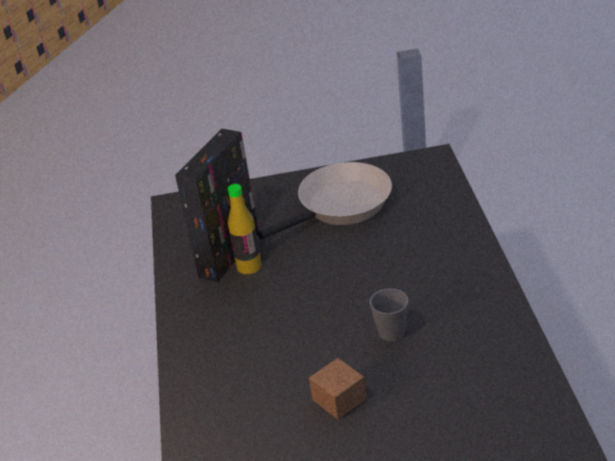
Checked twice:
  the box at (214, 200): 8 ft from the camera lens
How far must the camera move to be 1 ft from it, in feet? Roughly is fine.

7 ft

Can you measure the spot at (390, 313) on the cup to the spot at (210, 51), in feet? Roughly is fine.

10 ft

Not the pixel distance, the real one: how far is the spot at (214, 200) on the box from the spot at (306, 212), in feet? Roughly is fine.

1 ft

